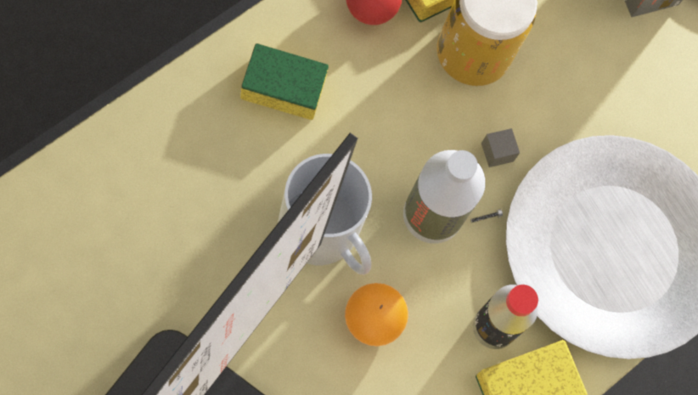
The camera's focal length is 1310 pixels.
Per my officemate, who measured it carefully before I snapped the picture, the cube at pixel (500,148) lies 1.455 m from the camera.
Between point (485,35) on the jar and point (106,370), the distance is 0.529 m.
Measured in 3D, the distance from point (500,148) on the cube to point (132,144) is 0.406 m.
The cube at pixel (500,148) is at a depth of 1.455 m.
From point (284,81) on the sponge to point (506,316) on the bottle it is 0.358 m.
